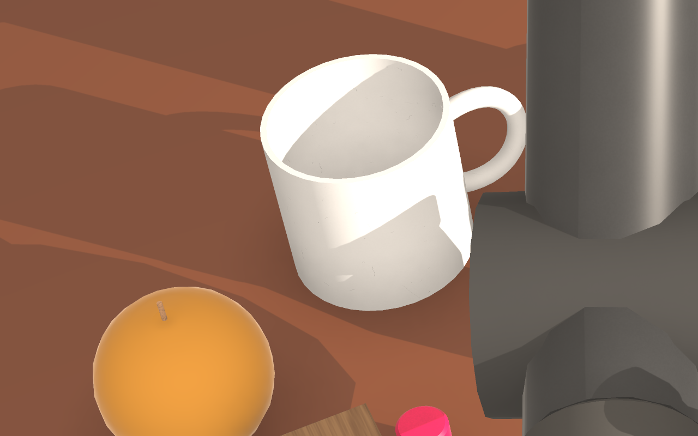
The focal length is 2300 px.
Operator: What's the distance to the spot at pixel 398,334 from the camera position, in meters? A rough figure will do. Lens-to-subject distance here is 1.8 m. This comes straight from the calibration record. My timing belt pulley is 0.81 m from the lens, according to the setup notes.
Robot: 1.8 m.
